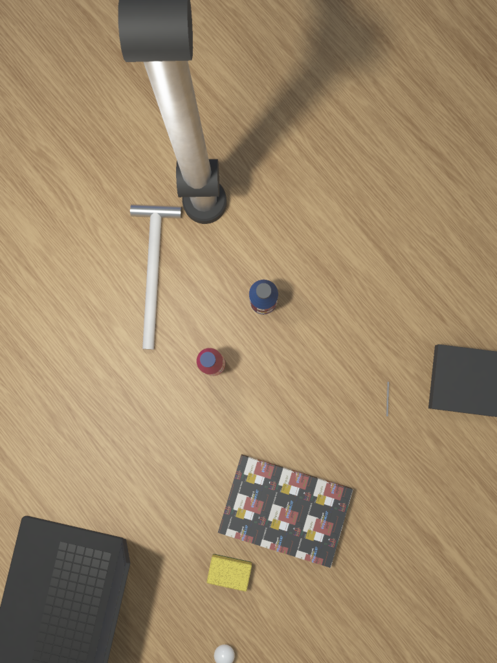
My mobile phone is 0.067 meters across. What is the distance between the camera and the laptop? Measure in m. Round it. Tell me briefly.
About 1.6 meters.

